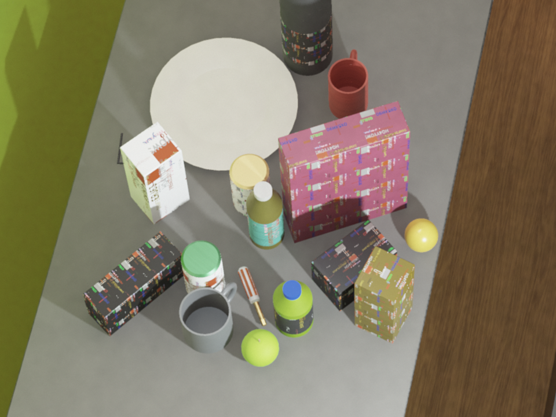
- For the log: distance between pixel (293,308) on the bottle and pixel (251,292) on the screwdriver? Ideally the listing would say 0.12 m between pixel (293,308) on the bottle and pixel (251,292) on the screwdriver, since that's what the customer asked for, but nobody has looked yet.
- Somewhere around 0.13 m.
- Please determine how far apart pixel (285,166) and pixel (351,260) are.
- Straight line: 0.23 m.
